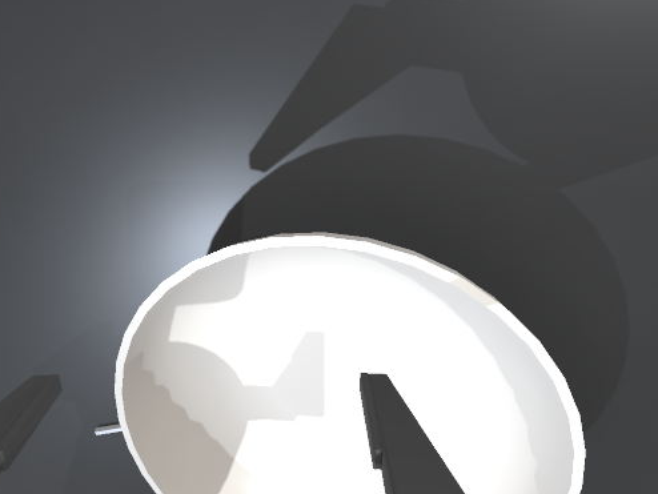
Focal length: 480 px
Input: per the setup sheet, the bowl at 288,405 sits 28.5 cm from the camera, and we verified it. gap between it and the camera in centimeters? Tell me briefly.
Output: The depth is 28.5 cm.
